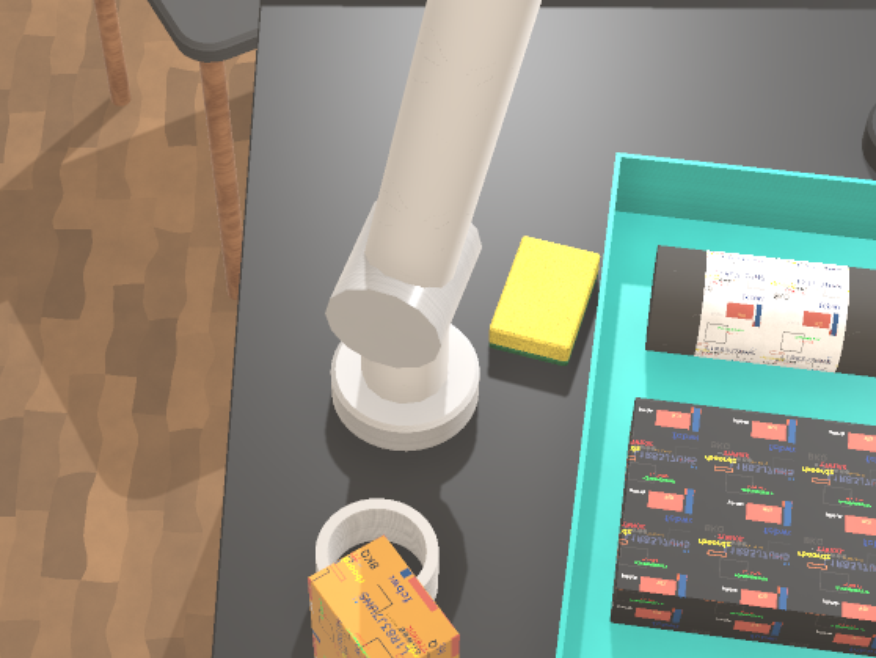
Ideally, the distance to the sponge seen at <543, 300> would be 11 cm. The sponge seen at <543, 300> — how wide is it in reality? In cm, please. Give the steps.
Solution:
Distance from the camera: about 172.4 cm
Edges: (505, 287), (583, 313)
Apparent size = sqrt((583 - 505)^2 + (313 - 287)^2) = 82 px
Focal length: about 2050 px
Real size = distance from the camera * apparent size / focal length = 172.4 * 82 / 2050 = 6.9 cm
